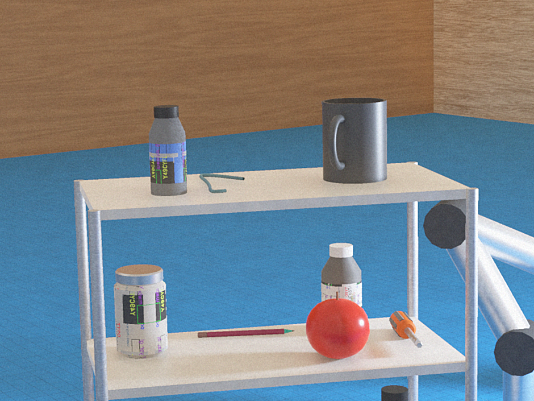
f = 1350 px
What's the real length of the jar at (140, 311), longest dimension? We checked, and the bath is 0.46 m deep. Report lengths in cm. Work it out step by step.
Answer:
Distance ≈ 169.2 cm
Edge pixels: (138, 264), (142, 357)
Apparent span = √((142 - 138)² + (357 - 264)²) = 93 px
Physical span = distance × apparent span / focal length = 169.2 × 93 / 1350 = 11.7 cm
